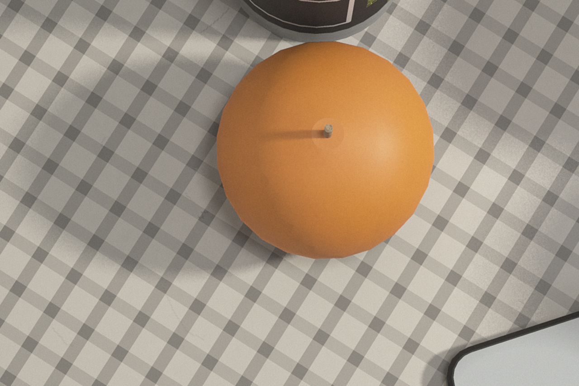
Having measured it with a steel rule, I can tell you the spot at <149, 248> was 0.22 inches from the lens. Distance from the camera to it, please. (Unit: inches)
I think there's been a mix-up: it looks like 26.8 inches, not 0.22 inches.
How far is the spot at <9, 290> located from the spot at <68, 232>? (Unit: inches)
1 inch.
